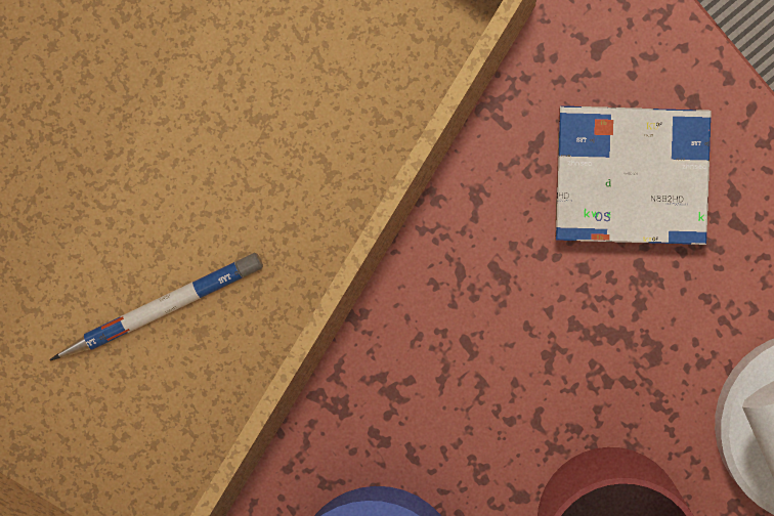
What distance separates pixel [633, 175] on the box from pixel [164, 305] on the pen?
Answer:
27.7 centimetres
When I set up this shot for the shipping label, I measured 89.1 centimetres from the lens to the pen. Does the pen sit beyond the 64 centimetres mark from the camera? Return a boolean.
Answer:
True
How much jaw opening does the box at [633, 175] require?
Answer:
8.5 centimetres
